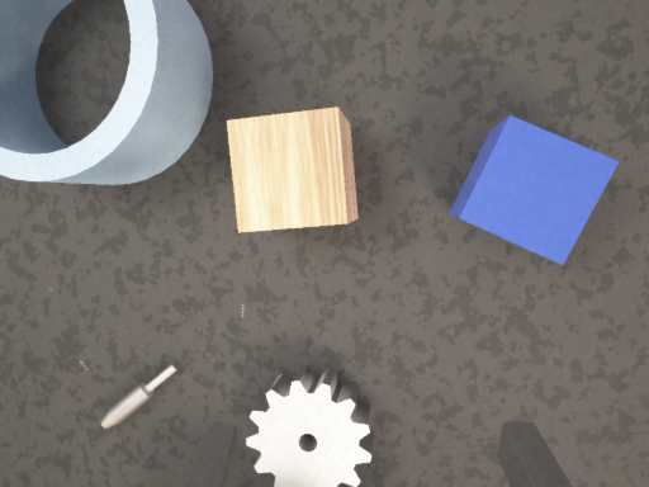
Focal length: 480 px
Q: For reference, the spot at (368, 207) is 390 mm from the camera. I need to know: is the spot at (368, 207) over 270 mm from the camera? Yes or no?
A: yes
